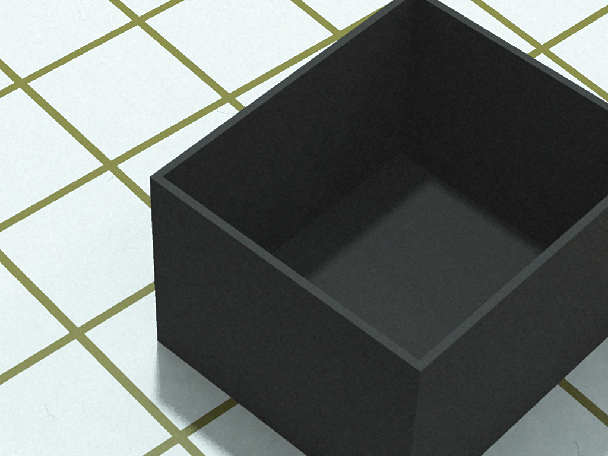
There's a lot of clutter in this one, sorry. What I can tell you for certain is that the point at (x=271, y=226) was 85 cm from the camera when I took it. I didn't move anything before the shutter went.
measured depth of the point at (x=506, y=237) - 87 cm
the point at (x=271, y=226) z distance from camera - 85 cm
